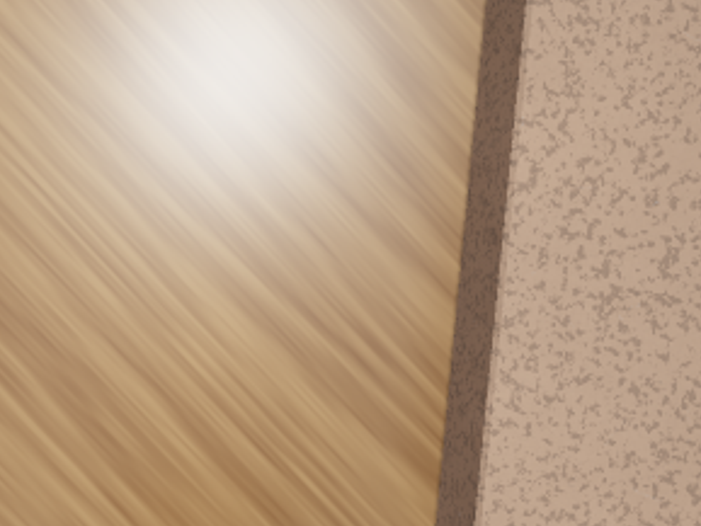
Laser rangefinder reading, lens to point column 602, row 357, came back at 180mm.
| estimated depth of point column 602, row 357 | 180mm |
